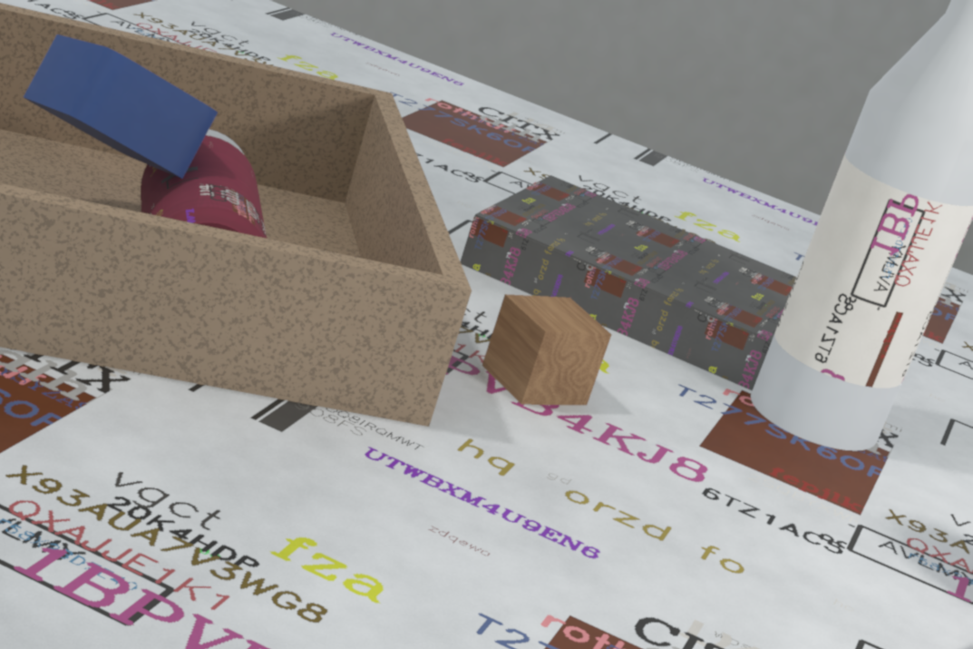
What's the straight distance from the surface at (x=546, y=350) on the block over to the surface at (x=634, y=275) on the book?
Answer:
approx. 161 millimetres
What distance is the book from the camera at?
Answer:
approx. 1123 millimetres
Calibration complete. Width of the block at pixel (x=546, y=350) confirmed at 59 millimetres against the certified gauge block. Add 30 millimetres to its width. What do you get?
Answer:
89 millimetres
